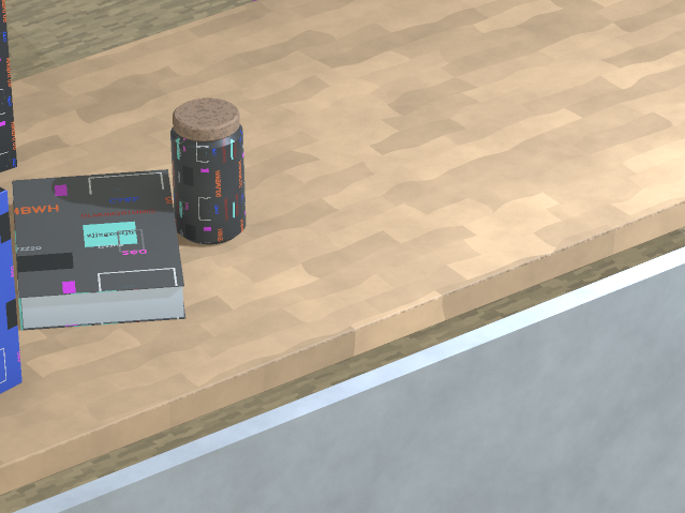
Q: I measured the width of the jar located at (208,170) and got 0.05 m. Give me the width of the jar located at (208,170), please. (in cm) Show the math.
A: Actual size = 5.0 cm, as given
No estimate is needed, so the answer is 5.0 cm.
